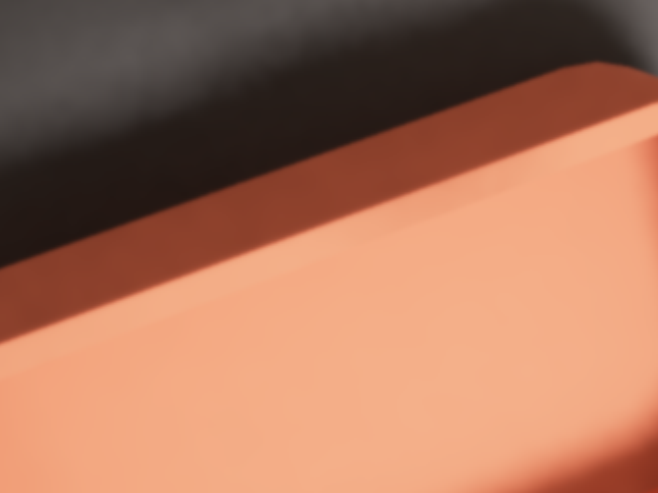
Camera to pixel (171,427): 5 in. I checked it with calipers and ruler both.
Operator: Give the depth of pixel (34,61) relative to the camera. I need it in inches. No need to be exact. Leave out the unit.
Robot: 4
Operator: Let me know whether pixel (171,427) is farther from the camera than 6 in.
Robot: no
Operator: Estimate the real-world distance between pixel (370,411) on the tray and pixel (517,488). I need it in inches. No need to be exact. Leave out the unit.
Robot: 1
